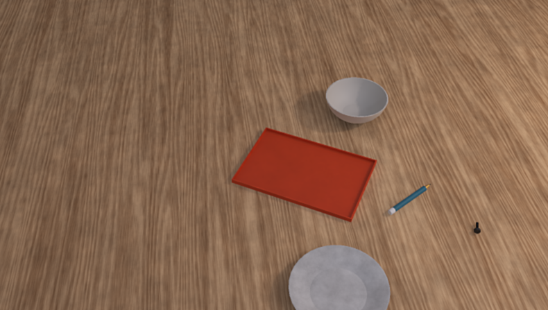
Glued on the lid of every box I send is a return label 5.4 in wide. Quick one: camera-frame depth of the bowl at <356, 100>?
60.7 in

